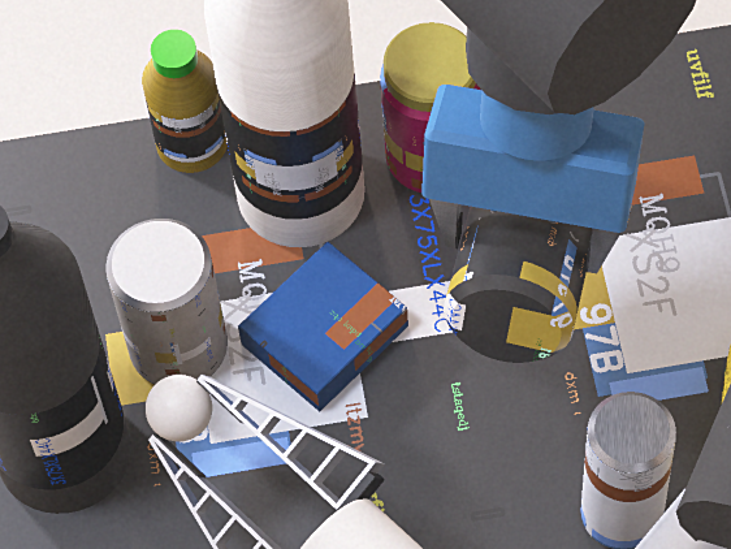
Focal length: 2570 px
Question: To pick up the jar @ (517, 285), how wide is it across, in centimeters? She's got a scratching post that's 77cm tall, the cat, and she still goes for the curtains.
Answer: 7cm.

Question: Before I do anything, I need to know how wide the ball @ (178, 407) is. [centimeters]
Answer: 4cm.

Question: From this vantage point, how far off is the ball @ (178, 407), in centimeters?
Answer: 151cm.

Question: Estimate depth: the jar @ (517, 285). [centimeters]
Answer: 145cm.

